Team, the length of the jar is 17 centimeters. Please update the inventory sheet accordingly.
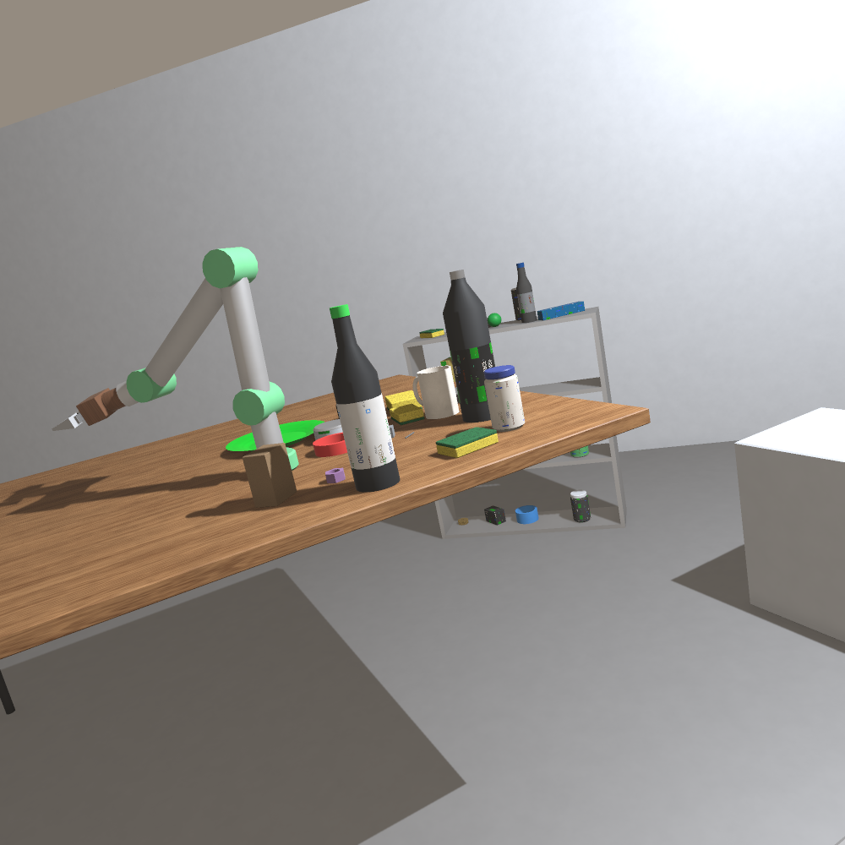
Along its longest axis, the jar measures 17 centimeters.
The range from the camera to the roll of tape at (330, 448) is 192 centimeters.
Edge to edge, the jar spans 8 centimeters.
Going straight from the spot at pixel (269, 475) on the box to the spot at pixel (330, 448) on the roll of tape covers 37 centimeters.
